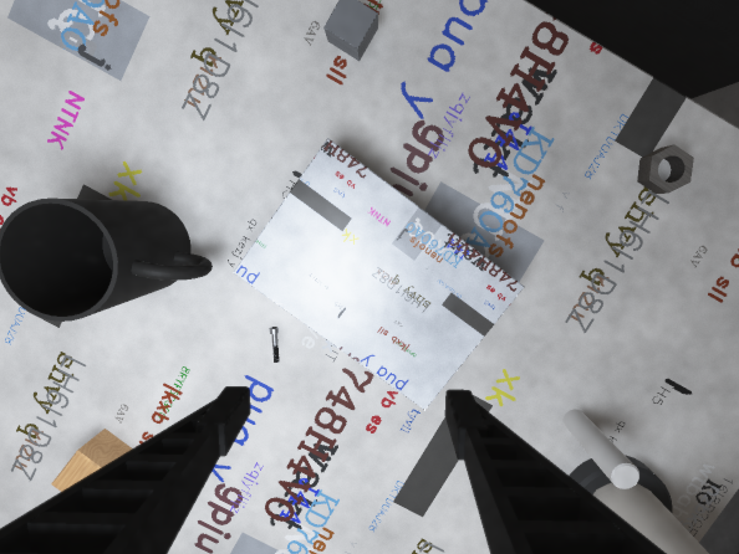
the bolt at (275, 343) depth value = 39 cm
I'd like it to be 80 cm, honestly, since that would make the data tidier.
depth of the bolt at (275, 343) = 39 cm
